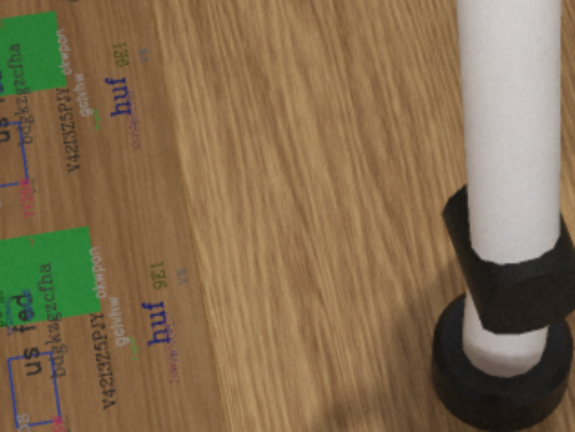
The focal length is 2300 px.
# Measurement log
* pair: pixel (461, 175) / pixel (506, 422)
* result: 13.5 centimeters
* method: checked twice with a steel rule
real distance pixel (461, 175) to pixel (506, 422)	13.5 centimeters
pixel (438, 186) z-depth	105.2 centimeters
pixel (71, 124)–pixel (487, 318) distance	113.2 centimeters
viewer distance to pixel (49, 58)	203 centimeters
